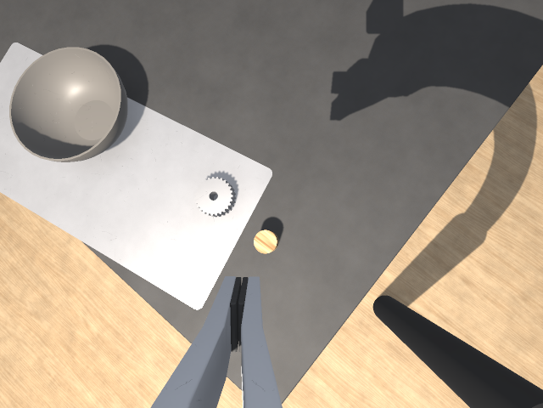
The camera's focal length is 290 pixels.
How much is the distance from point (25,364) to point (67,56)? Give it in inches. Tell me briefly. About 51 inches, straight-line.
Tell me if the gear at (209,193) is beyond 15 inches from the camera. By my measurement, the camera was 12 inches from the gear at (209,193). No
